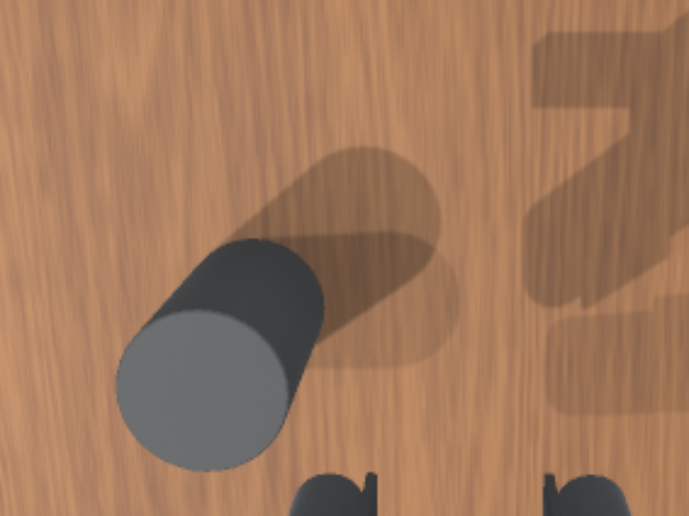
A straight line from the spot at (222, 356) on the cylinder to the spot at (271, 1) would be 76 mm long.
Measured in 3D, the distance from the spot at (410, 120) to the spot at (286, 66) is 27 mm.
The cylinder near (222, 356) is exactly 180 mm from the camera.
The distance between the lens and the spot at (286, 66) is 216 mm.
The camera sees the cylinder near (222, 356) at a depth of 180 mm.
